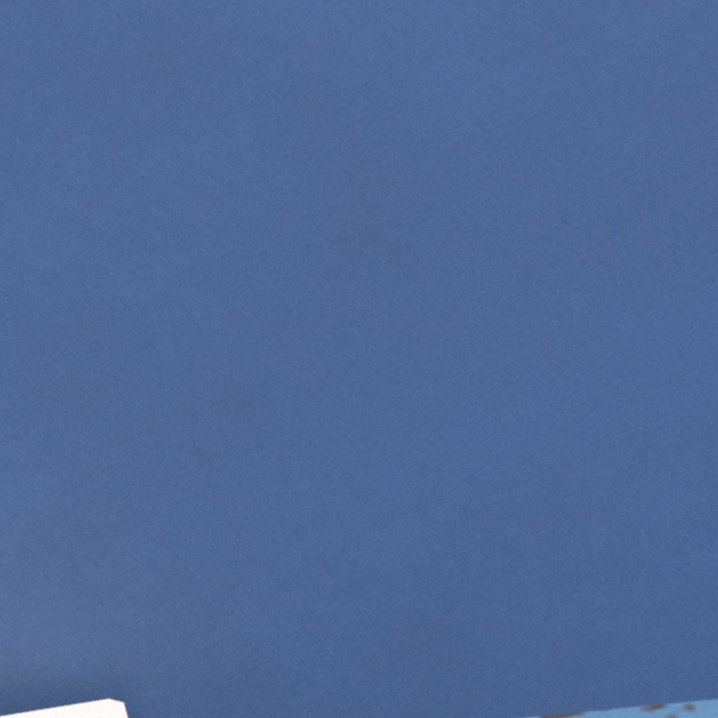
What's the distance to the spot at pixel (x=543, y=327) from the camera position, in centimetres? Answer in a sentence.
The depth is 34.3 cm.
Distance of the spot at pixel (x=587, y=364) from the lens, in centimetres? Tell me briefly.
Looks like 34.5 cm.
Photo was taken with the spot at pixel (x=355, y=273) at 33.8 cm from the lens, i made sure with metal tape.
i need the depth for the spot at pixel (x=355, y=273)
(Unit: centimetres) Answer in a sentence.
The camera is 33.8 cm from the spot at pixel (x=355, y=273).
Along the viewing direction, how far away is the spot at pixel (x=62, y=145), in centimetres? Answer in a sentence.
The depth is 32.9 cm.
